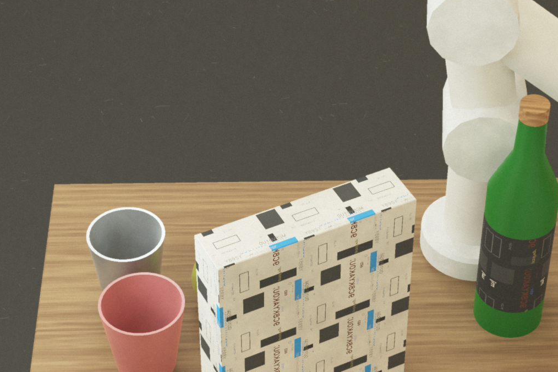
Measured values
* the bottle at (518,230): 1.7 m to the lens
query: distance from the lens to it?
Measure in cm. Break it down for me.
Distance from the camera ≈ 170.0 cm (as stated)
Answer: 170.0 cm
